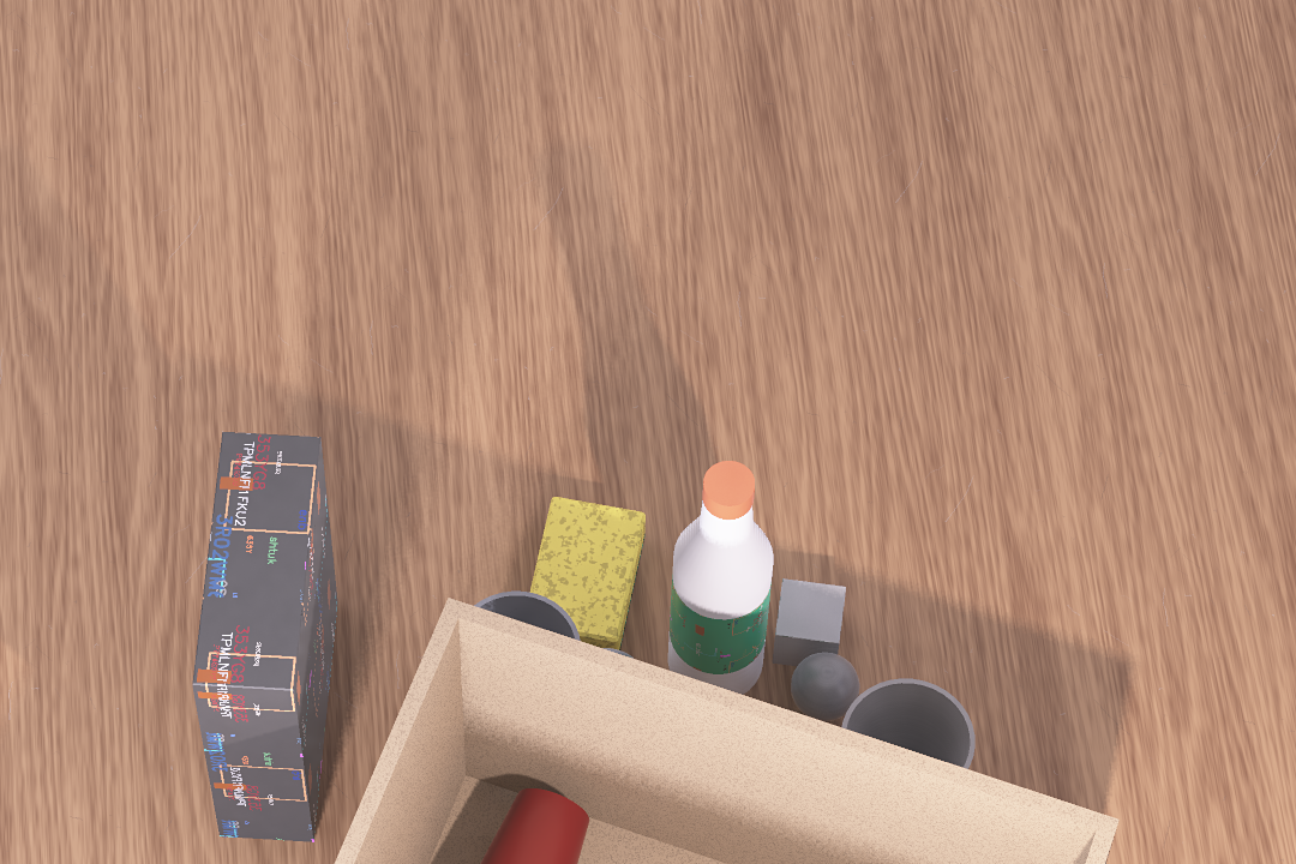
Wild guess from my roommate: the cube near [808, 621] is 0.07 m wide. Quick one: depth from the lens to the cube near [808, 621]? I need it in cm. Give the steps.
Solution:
True size ~ 3.9 cm
Opposite edges: (778, 621), (840, 628)
Apparent size = sqrt((840 - 778)**2 + (628 - 621)**2) = 62 px
Focal length ~ 4040 px
Depth = focal length * true size / apparent size = 4040 * 3.9 / 62 = 254.1 cm
